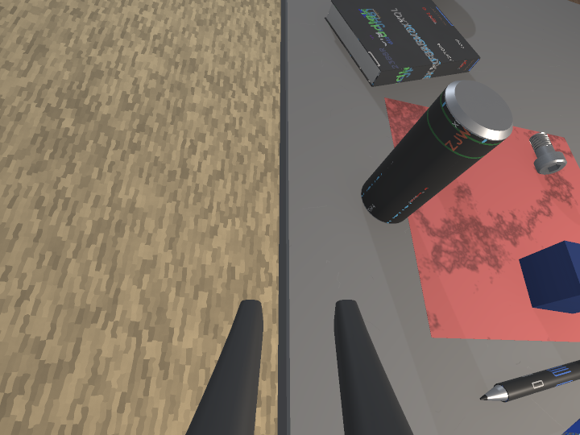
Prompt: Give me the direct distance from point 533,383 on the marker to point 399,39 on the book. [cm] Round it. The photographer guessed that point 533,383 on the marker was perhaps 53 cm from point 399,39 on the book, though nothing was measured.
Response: 40

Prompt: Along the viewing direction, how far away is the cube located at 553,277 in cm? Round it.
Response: 32

